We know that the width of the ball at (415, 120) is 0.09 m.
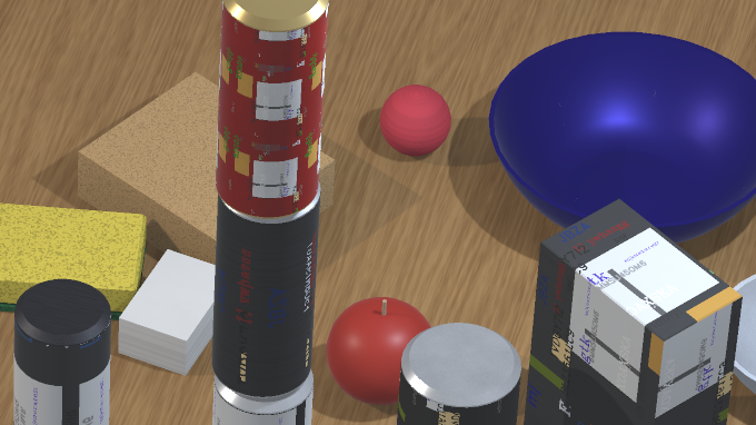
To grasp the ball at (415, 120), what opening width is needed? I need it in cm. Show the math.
True span = 9.0 cm, as given
There's nothing to calculate: the width is 9.0 cm.
